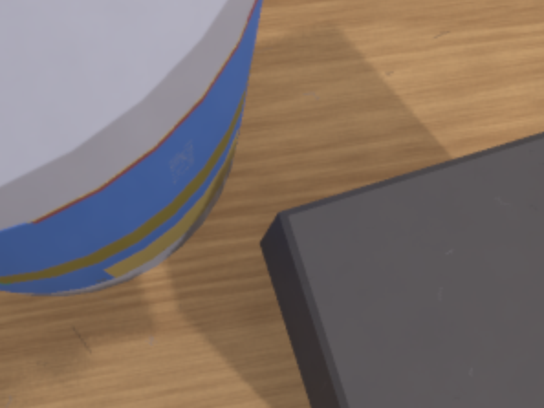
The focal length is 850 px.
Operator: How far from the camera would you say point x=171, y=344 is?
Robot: 15.5 cm
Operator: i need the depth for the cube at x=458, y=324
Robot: 11.6 cm
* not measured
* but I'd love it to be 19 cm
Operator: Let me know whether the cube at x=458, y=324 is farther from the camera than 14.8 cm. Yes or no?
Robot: No
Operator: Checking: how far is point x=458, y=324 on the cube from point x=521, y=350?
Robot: 0.9 cm
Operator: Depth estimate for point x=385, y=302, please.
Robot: 11.6 cm
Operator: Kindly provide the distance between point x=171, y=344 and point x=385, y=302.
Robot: 5.4 cm
